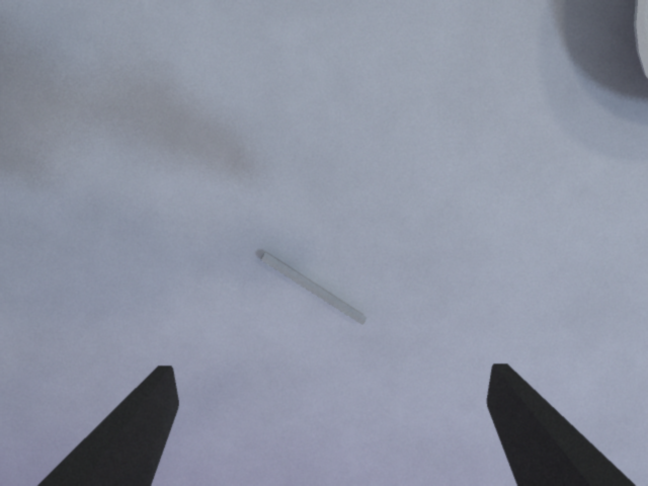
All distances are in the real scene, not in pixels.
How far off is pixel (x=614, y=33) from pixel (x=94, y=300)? 32.6 cm
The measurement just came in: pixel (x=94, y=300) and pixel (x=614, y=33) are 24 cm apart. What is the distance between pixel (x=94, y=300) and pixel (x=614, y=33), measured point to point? 24 cm
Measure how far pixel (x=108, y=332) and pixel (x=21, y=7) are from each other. 13.8 cm
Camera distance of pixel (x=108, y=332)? 20.3 cm
